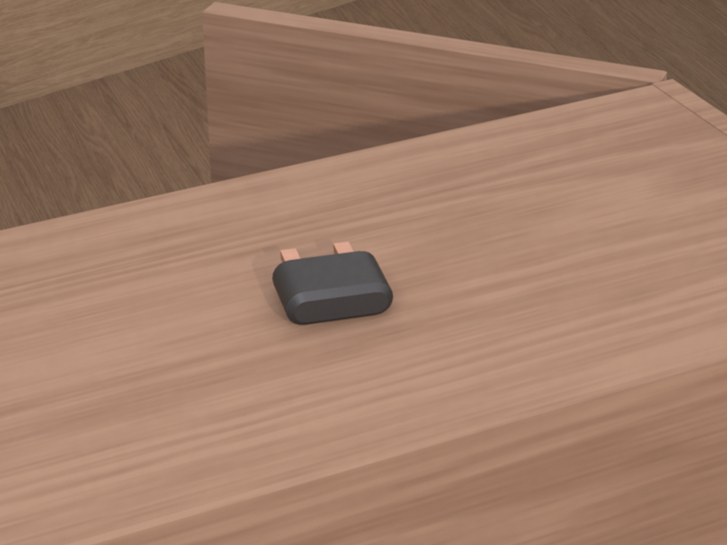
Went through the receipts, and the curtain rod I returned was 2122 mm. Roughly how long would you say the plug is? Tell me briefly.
I'd put the plug at 42 mm.
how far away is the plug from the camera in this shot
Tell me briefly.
That's 803 mm.
